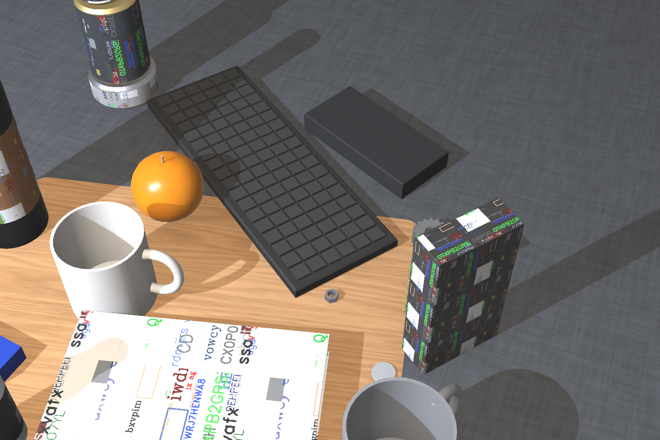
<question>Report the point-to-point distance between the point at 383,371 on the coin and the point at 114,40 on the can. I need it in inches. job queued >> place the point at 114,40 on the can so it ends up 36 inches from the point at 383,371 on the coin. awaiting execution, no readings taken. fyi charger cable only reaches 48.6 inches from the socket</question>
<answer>19.9</answer>
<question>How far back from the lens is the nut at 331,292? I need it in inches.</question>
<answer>35.8</answer>
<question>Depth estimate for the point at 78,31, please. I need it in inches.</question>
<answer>47.9</answer>
